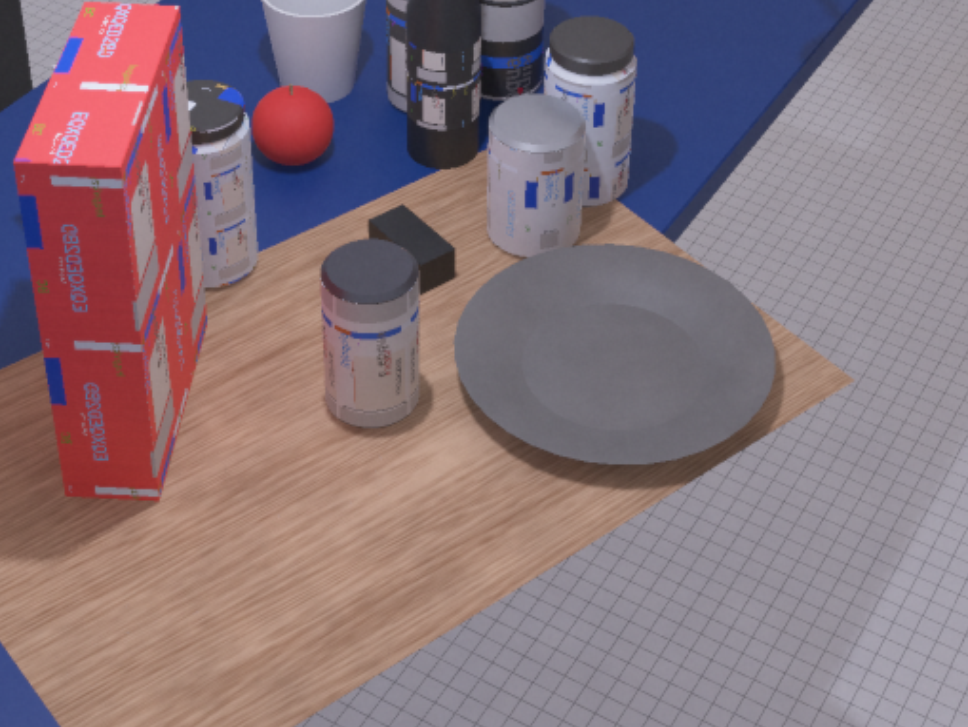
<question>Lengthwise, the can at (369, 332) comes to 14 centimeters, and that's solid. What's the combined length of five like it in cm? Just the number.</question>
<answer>70</answer>
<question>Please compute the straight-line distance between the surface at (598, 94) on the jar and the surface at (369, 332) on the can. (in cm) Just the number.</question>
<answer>32</answer>
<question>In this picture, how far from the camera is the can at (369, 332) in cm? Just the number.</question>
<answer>134</answer>
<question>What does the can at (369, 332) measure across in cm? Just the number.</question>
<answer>7</answer>
